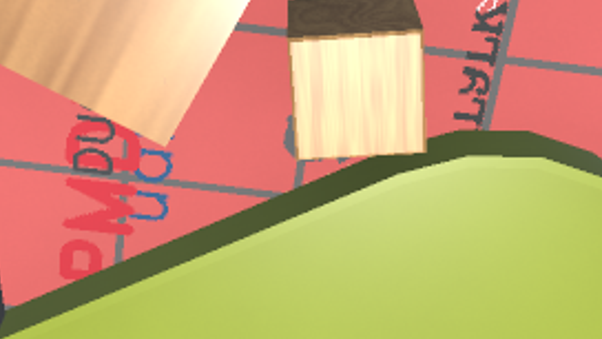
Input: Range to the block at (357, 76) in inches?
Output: 7.2 in
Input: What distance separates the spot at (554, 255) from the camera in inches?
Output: 8.8 in
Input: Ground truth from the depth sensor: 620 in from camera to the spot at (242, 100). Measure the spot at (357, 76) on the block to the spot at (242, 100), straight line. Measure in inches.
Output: 1.4 in
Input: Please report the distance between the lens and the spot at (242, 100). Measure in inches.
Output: 620 in can't be right. It looks like about 8.3 in.
